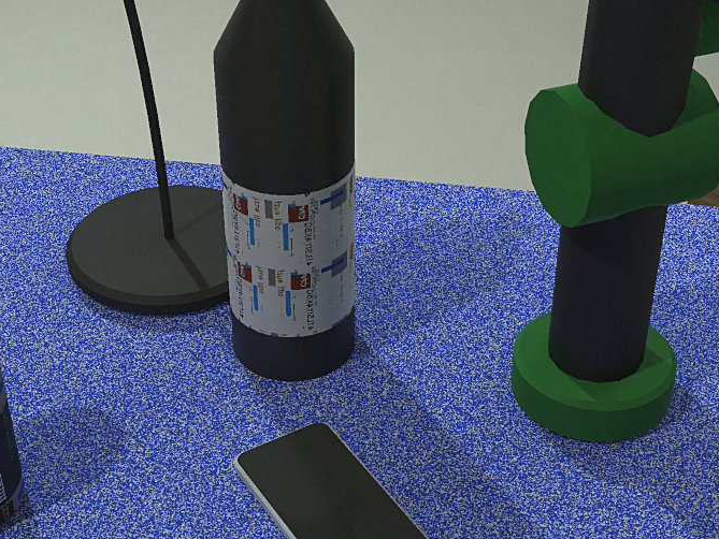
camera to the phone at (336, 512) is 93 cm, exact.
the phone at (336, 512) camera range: 93 cm
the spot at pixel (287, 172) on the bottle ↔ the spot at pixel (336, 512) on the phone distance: 23.6 cm
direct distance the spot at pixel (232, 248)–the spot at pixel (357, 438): 16.8 cm
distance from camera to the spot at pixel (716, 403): 103.4 cm
